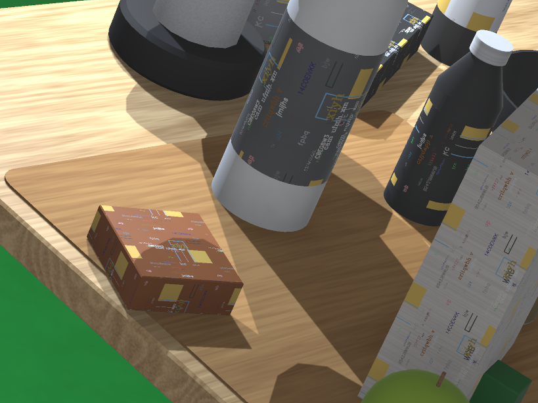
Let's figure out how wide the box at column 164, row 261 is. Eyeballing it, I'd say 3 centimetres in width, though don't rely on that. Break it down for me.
Distance ≈ 141.7 cm
Edge pixels: (98, 256), (232, 267)
Apparent size = √((232 - 98)² + (267 - 256)²) = 134 px
Focal length ≈ 2170 px
Real size = distance · apparent size / focal length = 141.7 · 134 / 2170 = 8.8 cm
